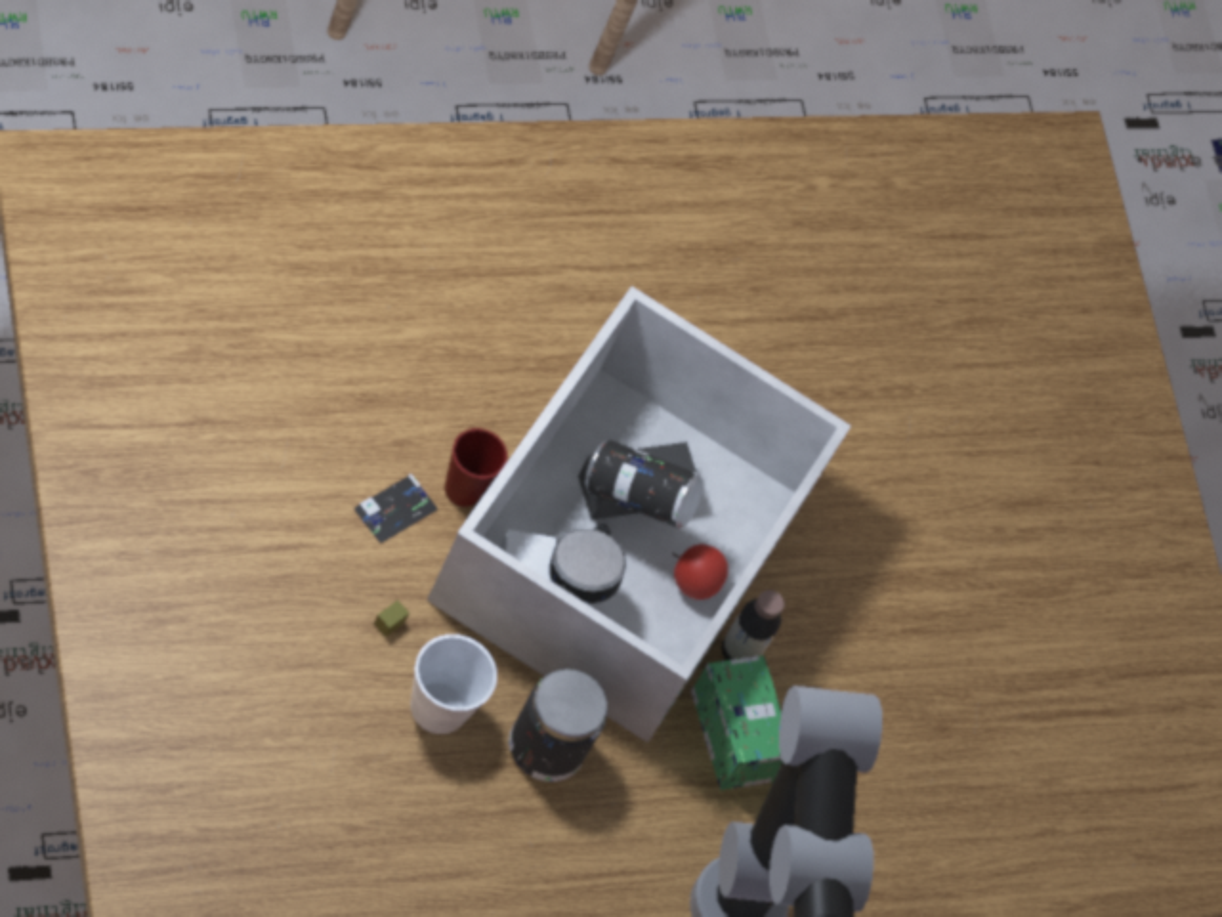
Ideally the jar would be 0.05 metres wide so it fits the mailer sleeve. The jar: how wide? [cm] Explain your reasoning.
Distance: about 464.2 cm
Endpoints: (523, 705), (592, 743)
Size in the image = sqrt((592 - 523)^2 + (743 - 705)^2) = 79 px
Focal length: about 4200 px
Physical size = distance * size in the image / focal length = 464.2 * 79 / 4200 = 8.7 cm
